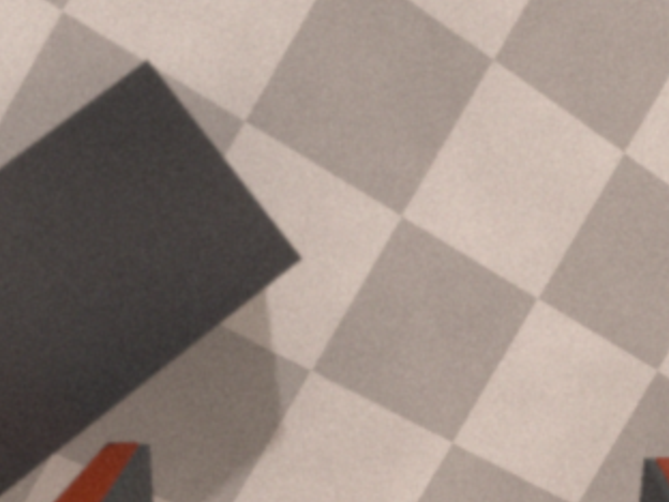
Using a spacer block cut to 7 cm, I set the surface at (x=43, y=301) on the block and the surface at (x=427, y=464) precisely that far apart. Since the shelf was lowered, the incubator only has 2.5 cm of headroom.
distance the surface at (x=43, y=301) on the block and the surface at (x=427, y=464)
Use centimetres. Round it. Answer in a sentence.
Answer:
Measured in 3D, the distance from the surface at (x=43, y=301) on the block to the surface at (x=427, y=464) is 7 cm.
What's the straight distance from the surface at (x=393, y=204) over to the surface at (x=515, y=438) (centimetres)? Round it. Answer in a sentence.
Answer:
Between the surface at (x=393, y=204) and the surface at (x=515, y=438), the distance is 4 cm.
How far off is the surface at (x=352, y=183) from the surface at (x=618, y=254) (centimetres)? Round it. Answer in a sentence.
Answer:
The vector from the surface at (x=618, y=254) to the surface at (x=352, y=183) has a length of 4 cm.
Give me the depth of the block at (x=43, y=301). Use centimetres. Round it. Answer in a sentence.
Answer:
Relative to the camera, the block at (x=43, y=301) sits at a depth of 8 cm.
